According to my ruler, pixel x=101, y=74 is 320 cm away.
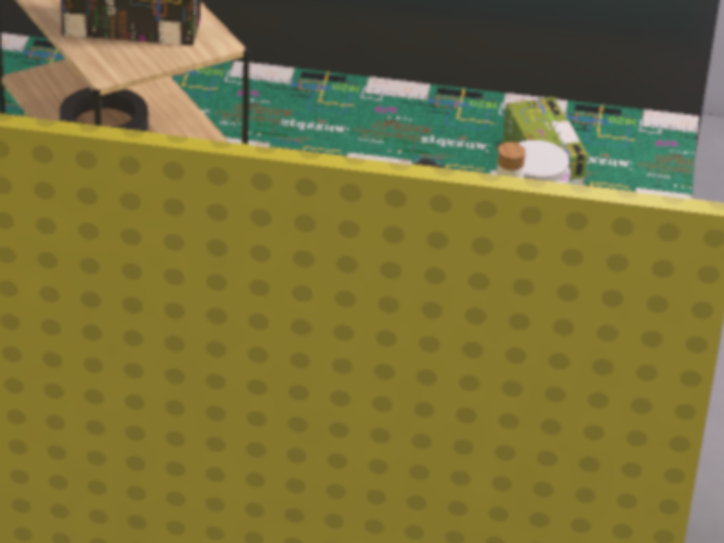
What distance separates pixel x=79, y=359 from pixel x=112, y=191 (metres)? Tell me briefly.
Straight line: 0.27 m.
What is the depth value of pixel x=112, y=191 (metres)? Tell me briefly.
The camera is 2.72 m from pixel x=112, y=191.
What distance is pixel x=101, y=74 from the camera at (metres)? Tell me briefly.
The camera is 3.2 m from pixel x=101, y=74.
